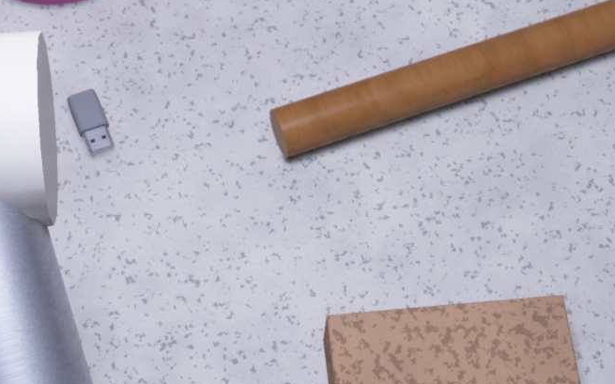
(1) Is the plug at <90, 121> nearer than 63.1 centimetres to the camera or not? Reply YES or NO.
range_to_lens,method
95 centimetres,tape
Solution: NO
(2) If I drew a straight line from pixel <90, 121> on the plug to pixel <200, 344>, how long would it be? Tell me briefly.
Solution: It comes to 15.6 centimetres.
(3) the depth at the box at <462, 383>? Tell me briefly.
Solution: 85.5 centimetres from the camera.
